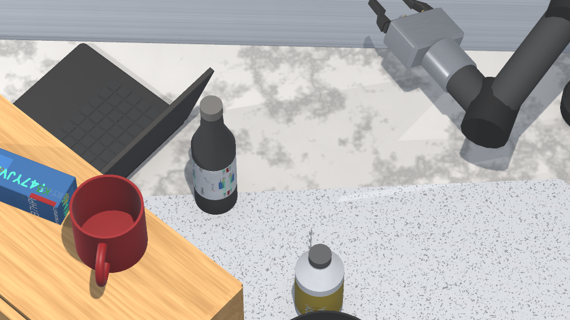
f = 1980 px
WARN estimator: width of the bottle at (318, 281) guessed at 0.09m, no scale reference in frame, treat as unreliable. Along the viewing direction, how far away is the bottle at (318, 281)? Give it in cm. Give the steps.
Actual size: about 6.4 cm
Endpoints: (294, 279), (343, 279)
Size in the image = 343 - 294 = 49 px
Depth = focal length * actual size / size in the image = 1980 * 6.4 / 49 = 258.6 cm
